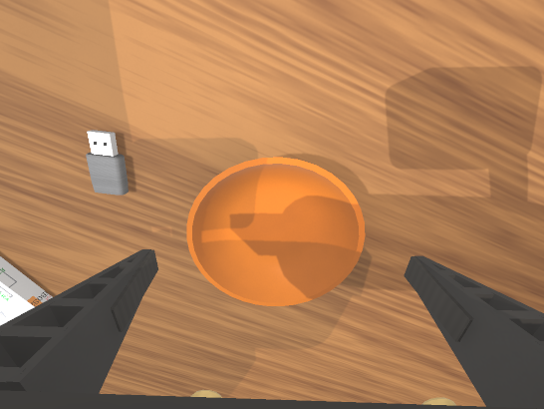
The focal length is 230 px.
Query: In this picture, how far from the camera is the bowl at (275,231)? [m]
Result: 0.14m
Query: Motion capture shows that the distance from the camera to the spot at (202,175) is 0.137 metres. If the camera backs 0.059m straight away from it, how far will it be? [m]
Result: 0.196m
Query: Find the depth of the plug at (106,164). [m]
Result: 0.124m
